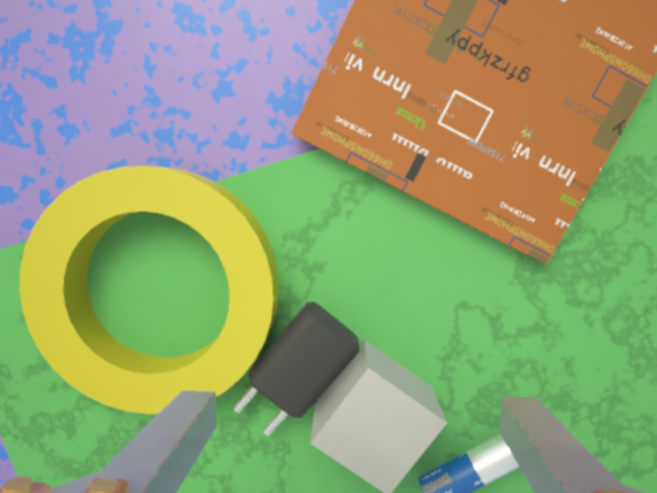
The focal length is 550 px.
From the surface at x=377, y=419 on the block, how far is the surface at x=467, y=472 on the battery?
About 67 millimetres.
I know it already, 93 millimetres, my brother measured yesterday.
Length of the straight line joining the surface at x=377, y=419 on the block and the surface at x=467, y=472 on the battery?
93 millimetres.
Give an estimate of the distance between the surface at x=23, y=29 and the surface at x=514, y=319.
About 379 millimetres.
